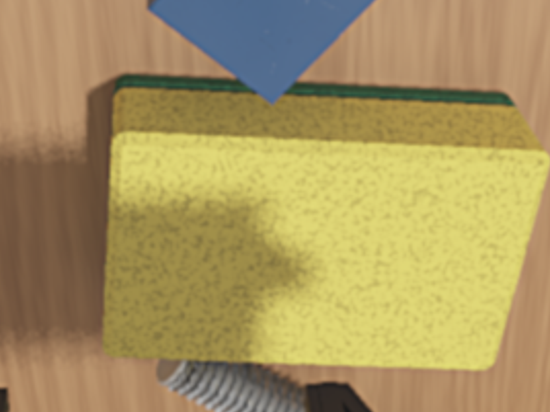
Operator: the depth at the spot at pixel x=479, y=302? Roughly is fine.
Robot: 10in
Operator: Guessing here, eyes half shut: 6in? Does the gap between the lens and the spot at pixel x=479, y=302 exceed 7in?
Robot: yes
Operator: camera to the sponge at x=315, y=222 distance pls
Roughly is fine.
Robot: 9in
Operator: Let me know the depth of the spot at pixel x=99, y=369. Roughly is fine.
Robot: 11in
